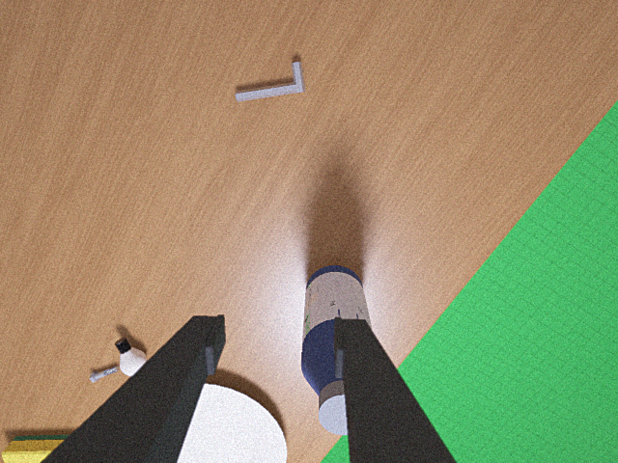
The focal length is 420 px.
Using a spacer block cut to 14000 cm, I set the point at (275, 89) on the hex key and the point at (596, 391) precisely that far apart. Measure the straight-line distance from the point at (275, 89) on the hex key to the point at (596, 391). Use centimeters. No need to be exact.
About 139 cm, going by the photo. Is 14000 cm a typo?
